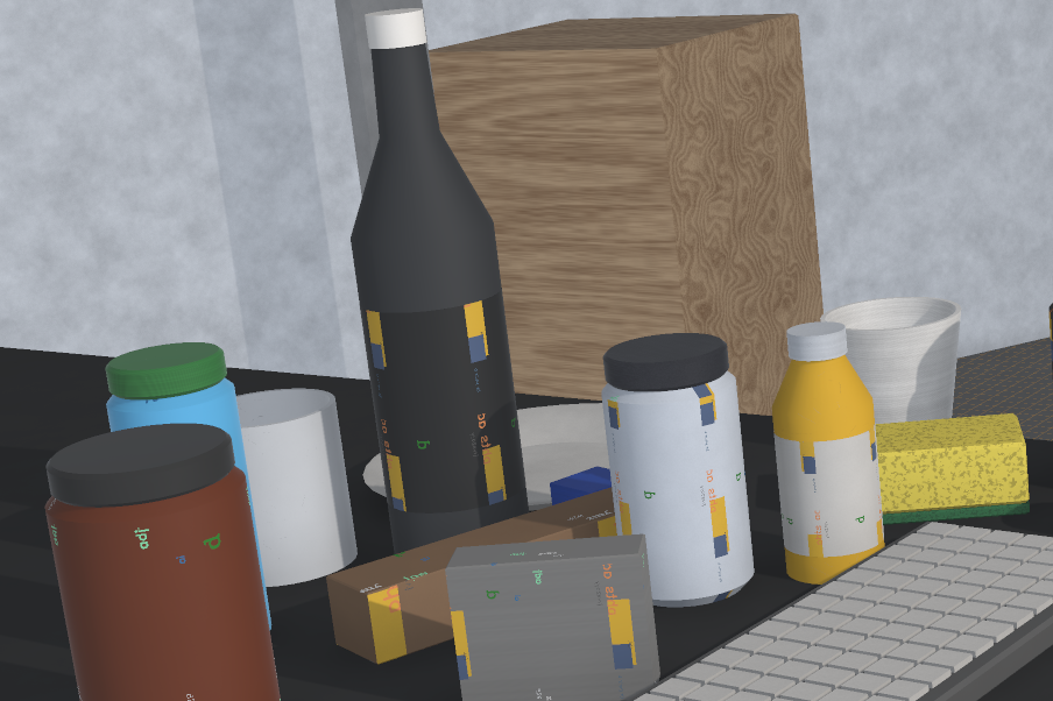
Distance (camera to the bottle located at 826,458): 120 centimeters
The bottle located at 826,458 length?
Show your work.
Distance = 120.0 cm (from the question)
Opposite edges: (815, 323), (837, 575)
Span in the image = √((837 - 815)² + (575 - 323)²) = 253 px
Focal length ≈ 2280 px
True span = distance · span in the image / focal length = 120.0 · 253 / 2280 = 13.3 cm
